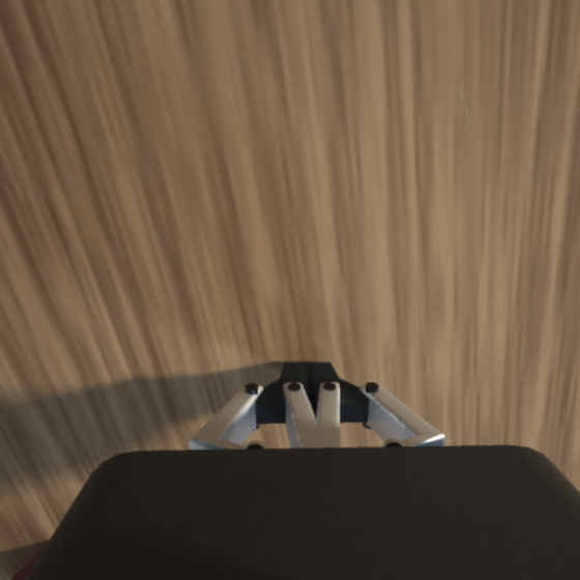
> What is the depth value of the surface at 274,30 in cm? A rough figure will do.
11 centimeters
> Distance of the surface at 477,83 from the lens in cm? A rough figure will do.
12 centimeters
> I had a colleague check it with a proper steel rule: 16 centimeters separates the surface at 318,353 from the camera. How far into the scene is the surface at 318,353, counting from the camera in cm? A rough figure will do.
16 centimeters
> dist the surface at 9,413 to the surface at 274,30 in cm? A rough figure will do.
19 centimeters
